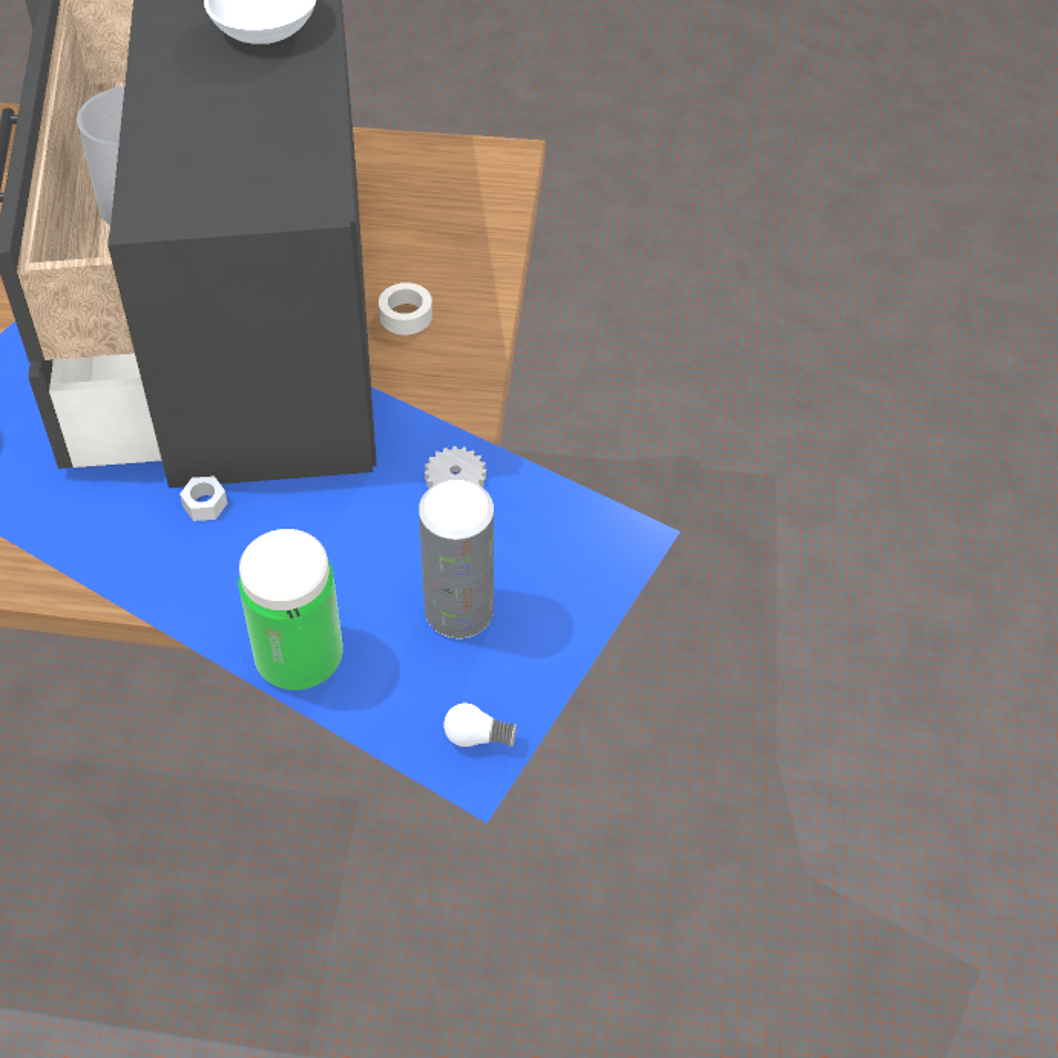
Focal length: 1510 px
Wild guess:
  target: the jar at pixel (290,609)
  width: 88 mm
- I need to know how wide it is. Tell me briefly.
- Something like 64 mm.
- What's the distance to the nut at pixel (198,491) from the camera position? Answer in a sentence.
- I'd say 1247 mm.
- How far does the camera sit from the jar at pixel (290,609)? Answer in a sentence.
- It's 1045 mm away.
